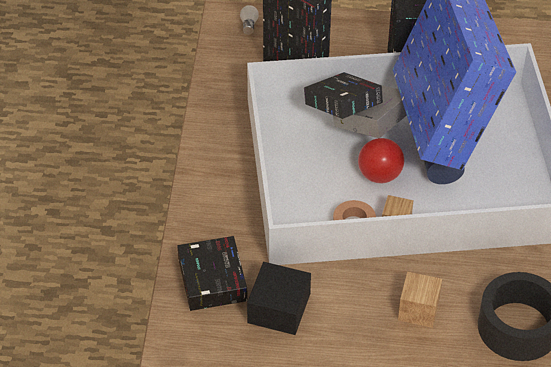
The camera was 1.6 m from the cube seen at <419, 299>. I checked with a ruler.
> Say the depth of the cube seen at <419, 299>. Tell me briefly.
1.6 m from the camera.
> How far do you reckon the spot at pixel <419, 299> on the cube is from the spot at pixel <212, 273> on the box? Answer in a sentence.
I get 0.23 m.
